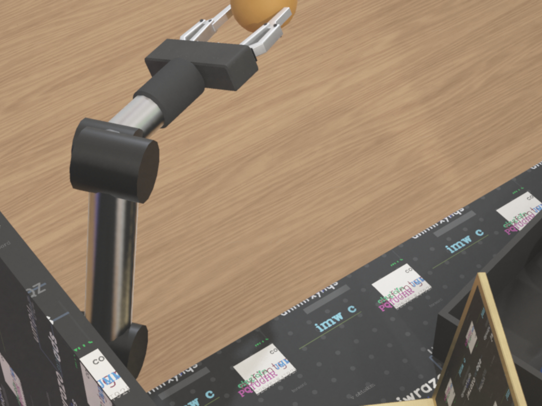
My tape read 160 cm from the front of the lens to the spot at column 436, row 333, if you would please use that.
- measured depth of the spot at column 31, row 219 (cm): 312
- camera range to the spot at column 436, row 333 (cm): 160
